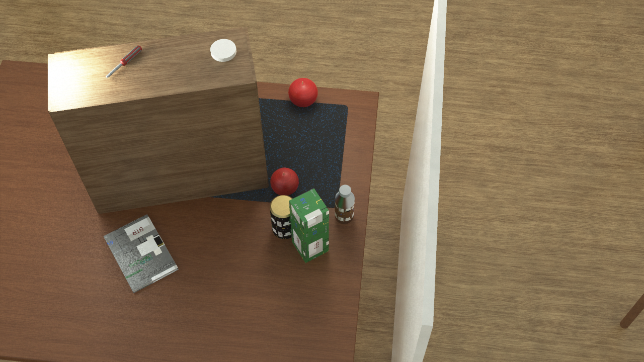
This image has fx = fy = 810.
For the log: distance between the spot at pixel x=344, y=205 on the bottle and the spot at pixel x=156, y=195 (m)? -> Around 0.49 meters.
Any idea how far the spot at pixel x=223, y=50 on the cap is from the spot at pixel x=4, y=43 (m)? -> Around 1.82 meters.
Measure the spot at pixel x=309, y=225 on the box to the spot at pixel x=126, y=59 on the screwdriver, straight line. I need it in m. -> Around 0.57 meters.
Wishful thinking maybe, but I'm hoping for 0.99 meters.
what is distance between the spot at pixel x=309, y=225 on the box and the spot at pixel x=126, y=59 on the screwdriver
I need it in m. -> Around 0.57 meters.
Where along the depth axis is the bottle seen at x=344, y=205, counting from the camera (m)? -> Around 2.05 meters.
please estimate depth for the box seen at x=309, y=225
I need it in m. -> Around 1.91 meters.
